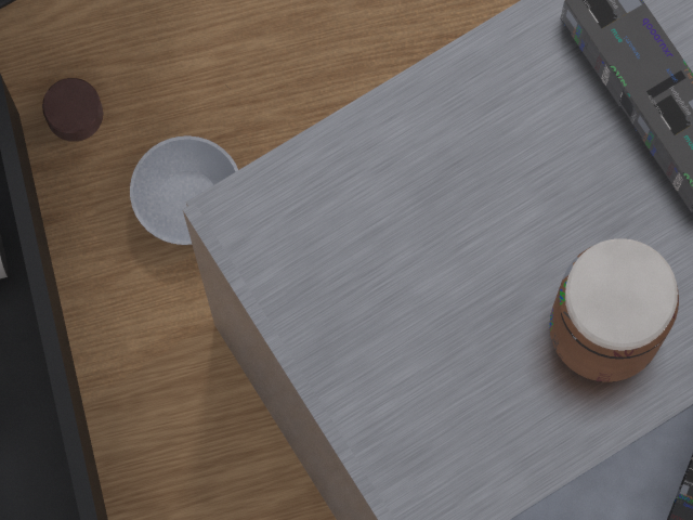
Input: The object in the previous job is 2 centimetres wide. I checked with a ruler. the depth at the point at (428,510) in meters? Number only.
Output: 1.73
